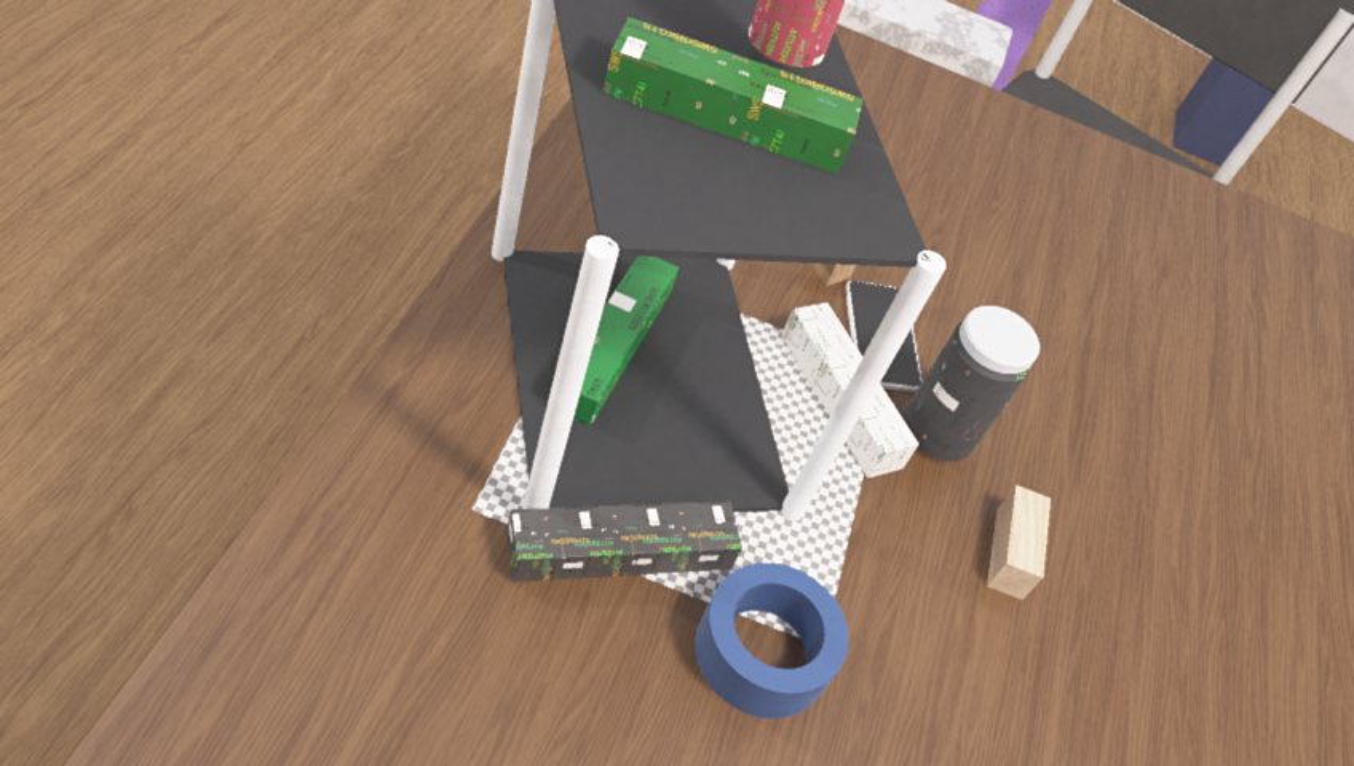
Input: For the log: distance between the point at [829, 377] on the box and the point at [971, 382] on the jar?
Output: The vector from the point at [829, 377] on the box to the point at [971, 382] on the jar has a length of 5.6 inches.
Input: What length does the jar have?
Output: The span of the jar along its longest direction is 6.2 inches.
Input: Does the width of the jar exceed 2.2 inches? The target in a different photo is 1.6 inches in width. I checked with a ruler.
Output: yes
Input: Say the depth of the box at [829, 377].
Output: The depth of the box at [829, 377] is 45 inches.
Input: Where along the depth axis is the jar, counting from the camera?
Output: Measured from the camera, the jar is 41.8 inches away.
